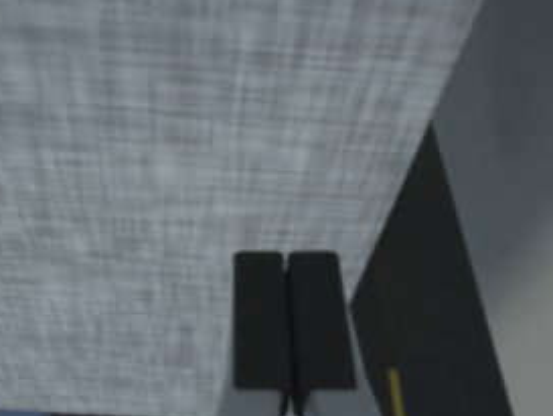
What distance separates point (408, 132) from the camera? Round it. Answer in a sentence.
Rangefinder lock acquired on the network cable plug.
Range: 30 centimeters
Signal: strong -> Point (408, 132) sits about 29 centimeters away.
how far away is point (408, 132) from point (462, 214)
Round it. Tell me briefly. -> approx 57 centimeters
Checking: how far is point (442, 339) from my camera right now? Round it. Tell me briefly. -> Estimated at 273 centimeters.
